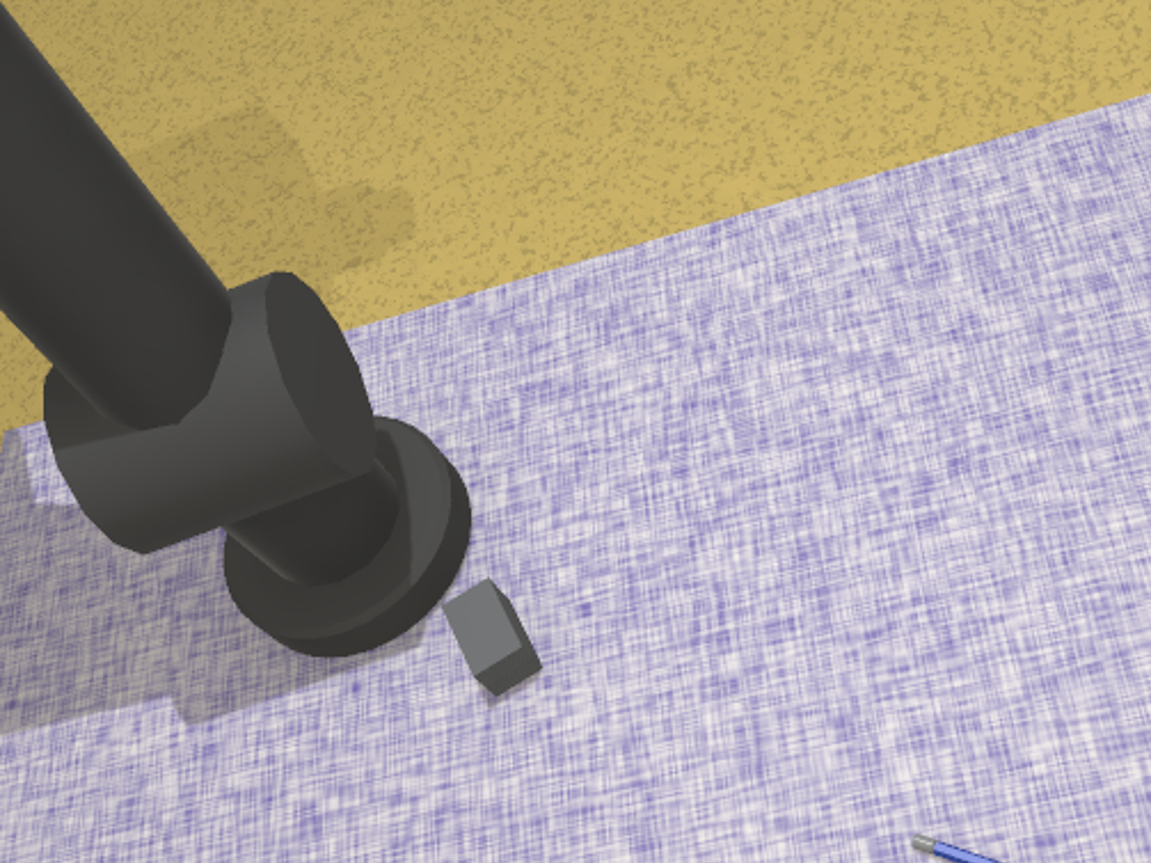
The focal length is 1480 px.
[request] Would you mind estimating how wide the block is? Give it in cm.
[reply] 3.3
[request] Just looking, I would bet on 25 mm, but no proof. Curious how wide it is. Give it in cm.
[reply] 3.3
